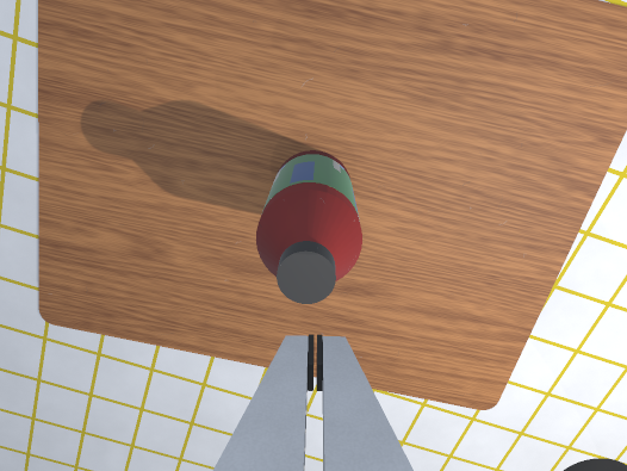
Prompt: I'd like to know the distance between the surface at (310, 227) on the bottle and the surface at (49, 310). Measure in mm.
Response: 317 mm

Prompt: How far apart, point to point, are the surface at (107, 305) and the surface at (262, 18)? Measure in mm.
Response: 290 mm

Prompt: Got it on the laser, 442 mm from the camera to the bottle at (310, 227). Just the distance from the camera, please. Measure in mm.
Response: 442 mm

